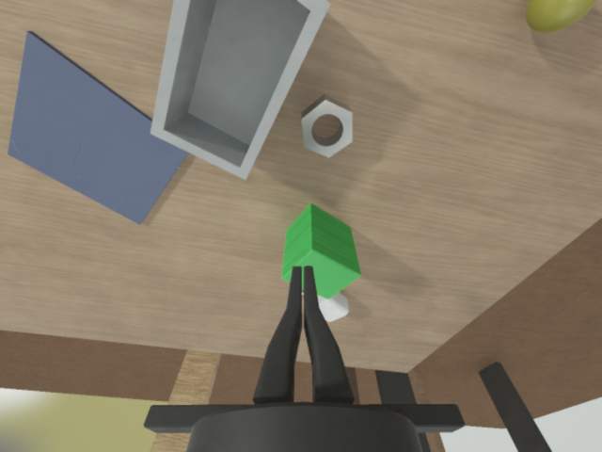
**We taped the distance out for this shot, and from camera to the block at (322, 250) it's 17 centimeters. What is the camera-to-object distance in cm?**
17 centimeters

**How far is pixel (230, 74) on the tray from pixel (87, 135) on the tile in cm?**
12 centimeters

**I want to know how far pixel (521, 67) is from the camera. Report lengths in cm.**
15 centimeters

